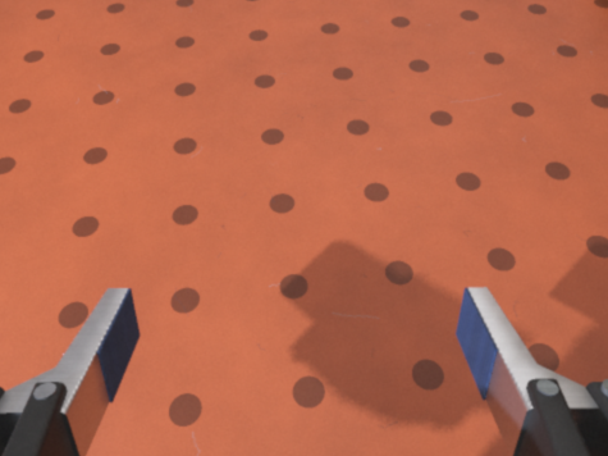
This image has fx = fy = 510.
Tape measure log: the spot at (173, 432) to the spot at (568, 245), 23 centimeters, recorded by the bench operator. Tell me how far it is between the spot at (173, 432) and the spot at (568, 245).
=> 23 centimeters
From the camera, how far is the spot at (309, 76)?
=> 37.8 centimeters
